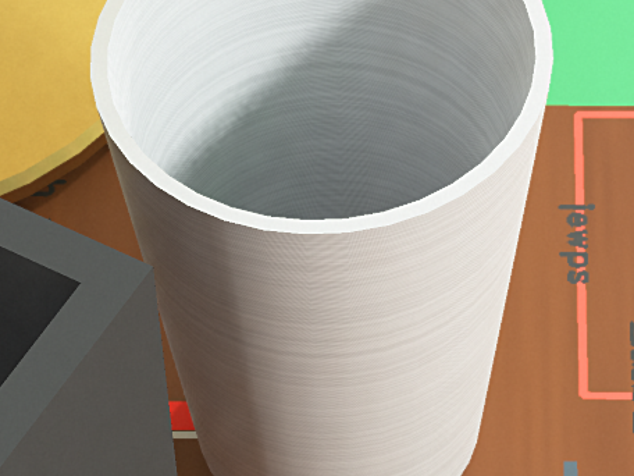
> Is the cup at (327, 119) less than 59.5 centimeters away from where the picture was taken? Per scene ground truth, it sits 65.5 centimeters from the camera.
no
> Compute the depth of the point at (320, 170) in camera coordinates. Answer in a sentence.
The depth is 66.5 centimeters.
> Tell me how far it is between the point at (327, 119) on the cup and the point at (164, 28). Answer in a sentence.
I get 4.9 centimeters.
